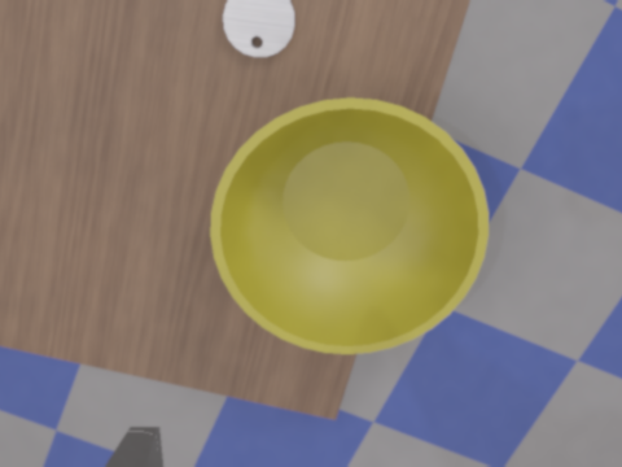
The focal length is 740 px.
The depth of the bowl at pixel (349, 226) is 26 centimeters.
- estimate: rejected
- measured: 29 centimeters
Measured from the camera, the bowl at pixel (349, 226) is 29 centimeters away.
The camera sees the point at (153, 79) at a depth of 27 centimeters.
